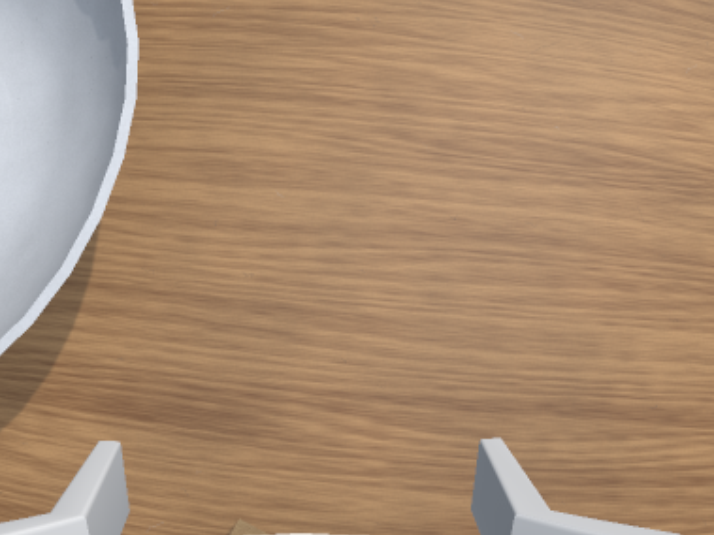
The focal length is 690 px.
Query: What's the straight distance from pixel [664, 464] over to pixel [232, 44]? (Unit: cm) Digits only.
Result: 18.7
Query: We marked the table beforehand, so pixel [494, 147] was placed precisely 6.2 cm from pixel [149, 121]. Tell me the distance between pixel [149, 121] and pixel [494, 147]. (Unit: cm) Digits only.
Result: 6.2
